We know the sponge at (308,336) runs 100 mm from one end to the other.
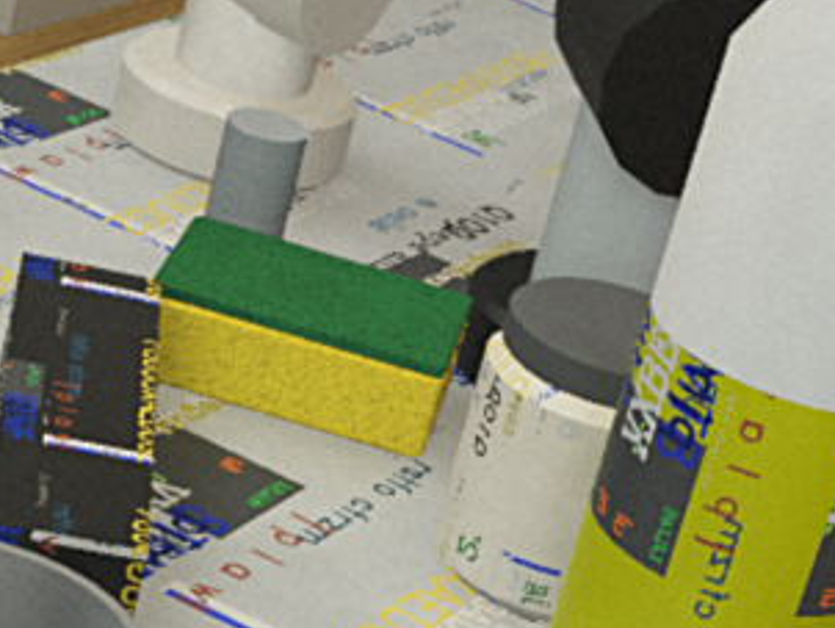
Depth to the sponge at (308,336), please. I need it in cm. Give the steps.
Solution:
True span = 10.0 cm (from the question)
Opposite edges: (160, 293), (449, 379)
Apparent span = √((449 − 160)² + (379 − 293)²) = 302 px
Focal length ≈ 3030 px
Depth = focal length × true span / apparent span = 3030 × 10.0 / 302 = 100.3 cm
